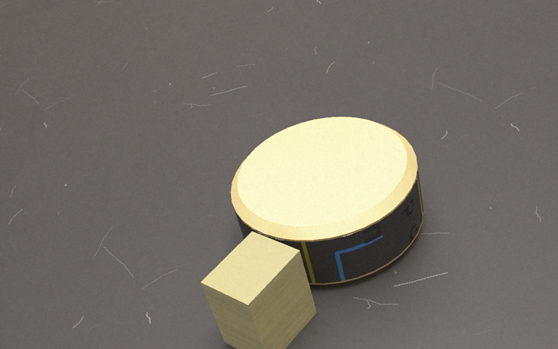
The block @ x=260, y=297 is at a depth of 305 mm.
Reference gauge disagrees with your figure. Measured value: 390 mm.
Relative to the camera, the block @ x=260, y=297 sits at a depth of 390 mm.
